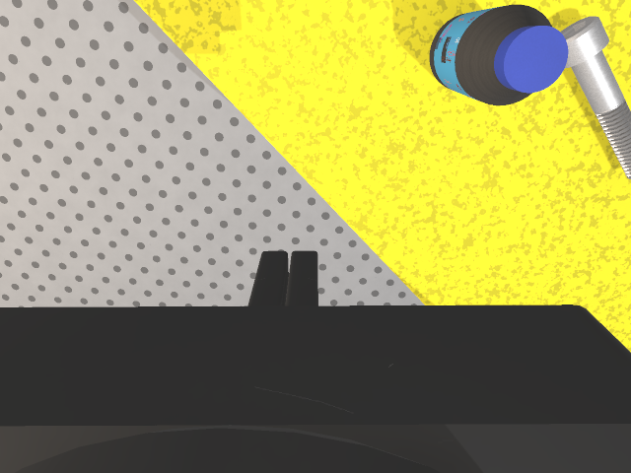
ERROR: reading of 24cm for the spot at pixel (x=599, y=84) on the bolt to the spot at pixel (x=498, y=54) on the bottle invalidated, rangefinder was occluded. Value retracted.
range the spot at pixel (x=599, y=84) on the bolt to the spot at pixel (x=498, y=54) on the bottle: 13cm.
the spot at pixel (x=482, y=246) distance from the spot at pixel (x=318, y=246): 79.3cm.
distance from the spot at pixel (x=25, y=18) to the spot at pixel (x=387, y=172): 100.7cm.
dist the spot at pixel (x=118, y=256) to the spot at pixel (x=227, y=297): 32cm.
